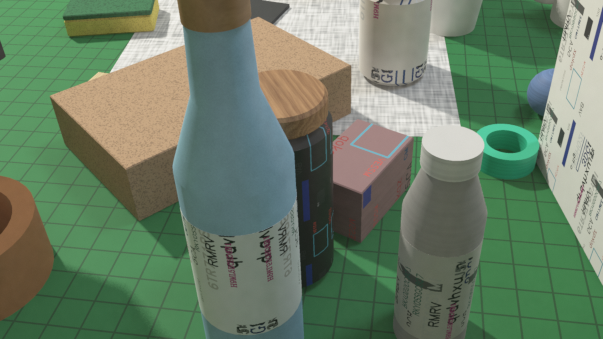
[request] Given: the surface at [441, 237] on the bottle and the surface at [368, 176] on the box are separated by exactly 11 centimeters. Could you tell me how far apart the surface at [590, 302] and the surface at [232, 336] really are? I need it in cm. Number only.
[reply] 19.7
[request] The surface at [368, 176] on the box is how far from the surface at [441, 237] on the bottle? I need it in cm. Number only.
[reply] 11
